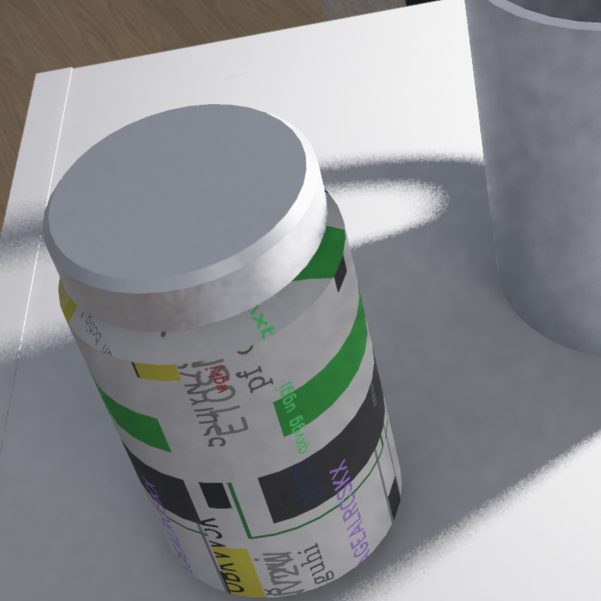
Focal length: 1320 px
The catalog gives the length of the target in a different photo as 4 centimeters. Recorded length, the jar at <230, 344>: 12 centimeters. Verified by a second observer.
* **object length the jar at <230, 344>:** 12 centimeters
